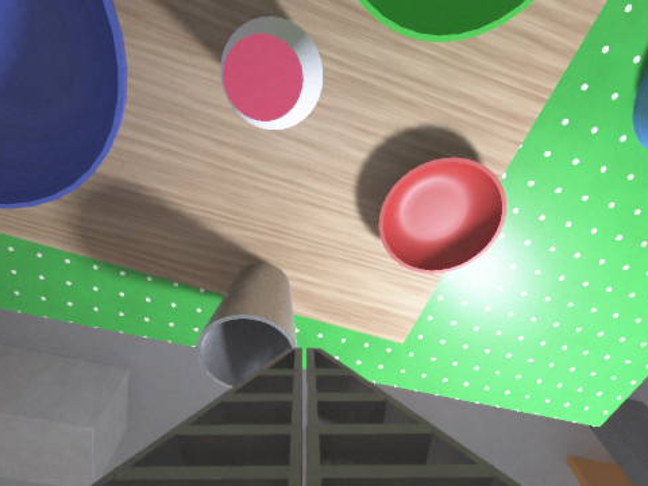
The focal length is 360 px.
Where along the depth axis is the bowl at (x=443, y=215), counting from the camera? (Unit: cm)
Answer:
27.3 cm
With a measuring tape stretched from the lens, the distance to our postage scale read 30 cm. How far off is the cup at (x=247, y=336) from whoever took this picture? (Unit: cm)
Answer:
27.9 cm
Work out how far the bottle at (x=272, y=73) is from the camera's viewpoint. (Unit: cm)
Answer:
13.3 cm
